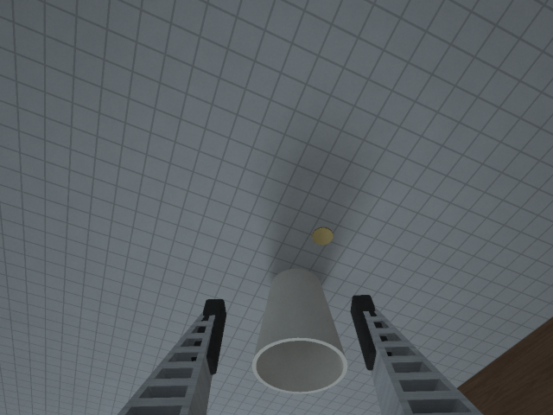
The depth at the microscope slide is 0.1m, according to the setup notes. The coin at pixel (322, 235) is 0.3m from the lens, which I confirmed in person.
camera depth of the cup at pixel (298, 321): 0.25m
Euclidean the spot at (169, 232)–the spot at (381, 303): 0.26m
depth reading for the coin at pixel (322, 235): 0.3m
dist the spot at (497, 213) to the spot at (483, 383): 0.65m
